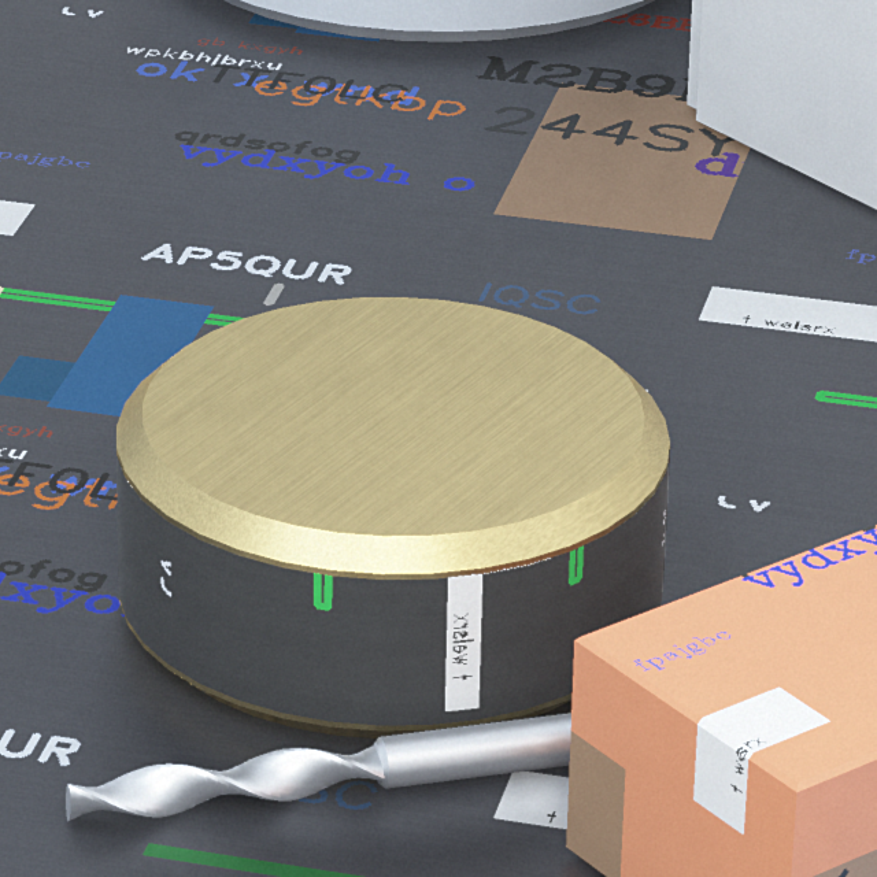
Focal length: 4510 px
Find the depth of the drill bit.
Around 0.657 m.

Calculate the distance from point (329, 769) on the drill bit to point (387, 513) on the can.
Around 0.039 m.

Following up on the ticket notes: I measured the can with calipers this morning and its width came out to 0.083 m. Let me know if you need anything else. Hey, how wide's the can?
0.083 m.

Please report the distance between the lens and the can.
Around 0.662 m.

